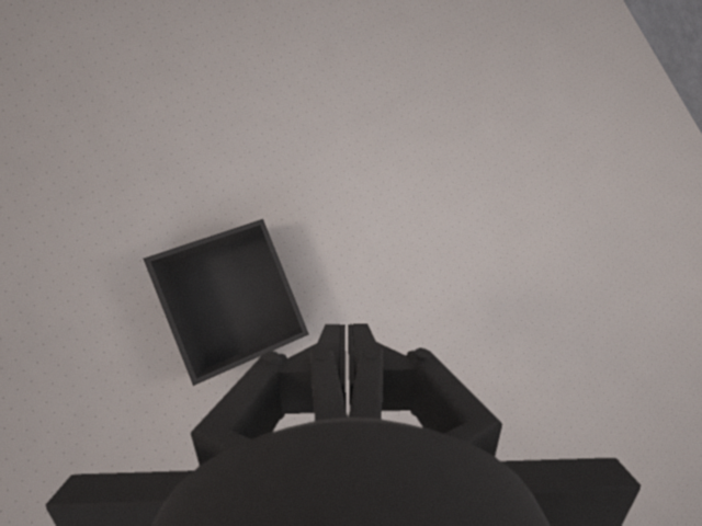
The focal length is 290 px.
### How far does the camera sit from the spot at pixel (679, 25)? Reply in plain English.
It's about 60.5 inches away.

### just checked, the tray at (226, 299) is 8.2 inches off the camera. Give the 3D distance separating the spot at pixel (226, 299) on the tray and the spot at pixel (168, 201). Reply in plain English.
Straight line: 3.3 inches.

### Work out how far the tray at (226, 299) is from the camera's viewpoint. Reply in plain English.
8.2 inches.

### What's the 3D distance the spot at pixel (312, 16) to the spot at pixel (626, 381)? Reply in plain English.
I get 17.7 inches.

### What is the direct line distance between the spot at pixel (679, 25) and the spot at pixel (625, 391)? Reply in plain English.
It comes to 87 inches.

